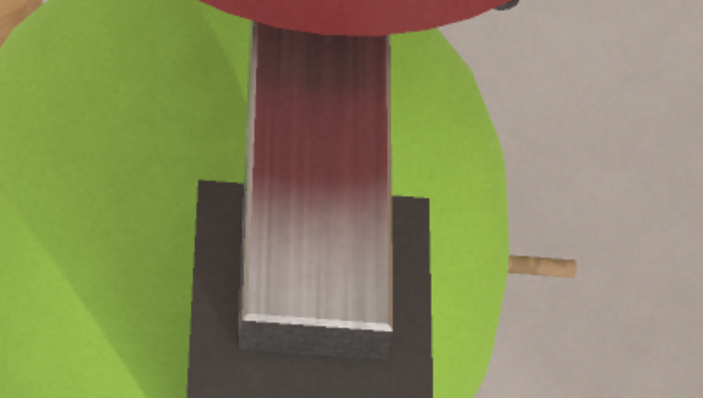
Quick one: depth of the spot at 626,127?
1551mm
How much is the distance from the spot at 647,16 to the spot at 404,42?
1330mm
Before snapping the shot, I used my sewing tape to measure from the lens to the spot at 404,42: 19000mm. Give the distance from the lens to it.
About 312mm, going by the photo. Is 19000mm a typo?
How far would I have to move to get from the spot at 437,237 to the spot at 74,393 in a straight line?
49mm
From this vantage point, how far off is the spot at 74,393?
301mm
